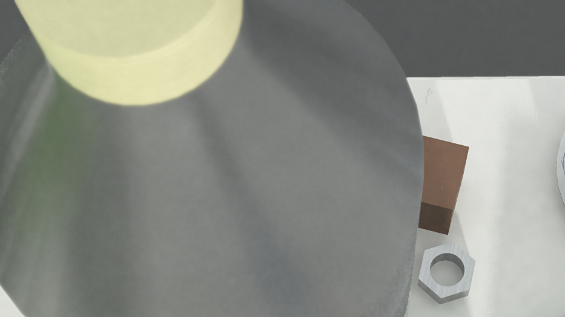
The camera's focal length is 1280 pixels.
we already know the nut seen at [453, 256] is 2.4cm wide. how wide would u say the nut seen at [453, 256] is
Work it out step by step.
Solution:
Actual span = 2.4 cm (given)
So the width is 2.4 cm.
